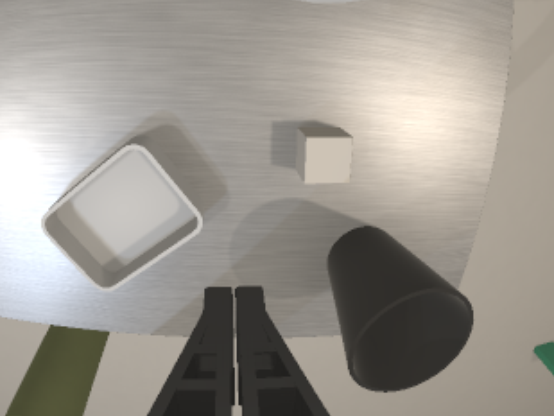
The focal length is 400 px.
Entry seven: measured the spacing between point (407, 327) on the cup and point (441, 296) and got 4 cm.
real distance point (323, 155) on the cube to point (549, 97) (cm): 144
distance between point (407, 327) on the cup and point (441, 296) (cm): 4
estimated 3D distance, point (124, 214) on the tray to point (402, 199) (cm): 21
